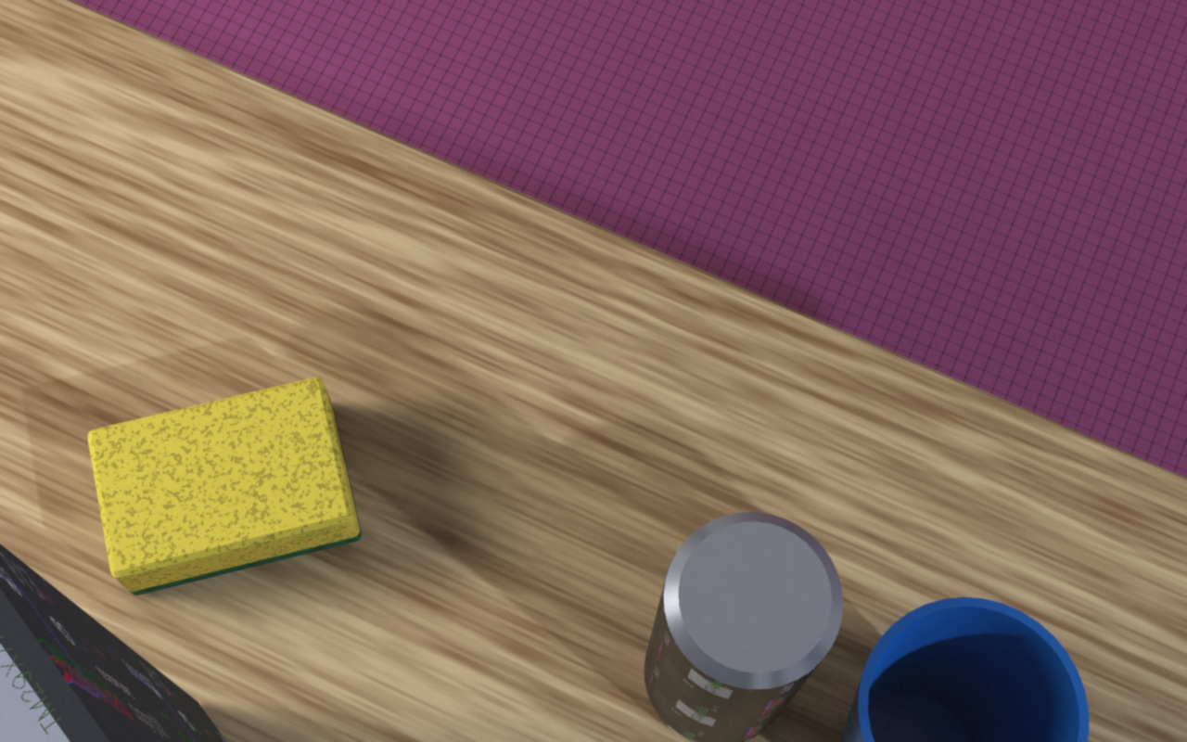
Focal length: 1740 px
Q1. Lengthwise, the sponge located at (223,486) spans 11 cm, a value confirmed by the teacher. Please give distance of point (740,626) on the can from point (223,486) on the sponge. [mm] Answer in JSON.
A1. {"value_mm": 267}

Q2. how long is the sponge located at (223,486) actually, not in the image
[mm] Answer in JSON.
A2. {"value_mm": 110}

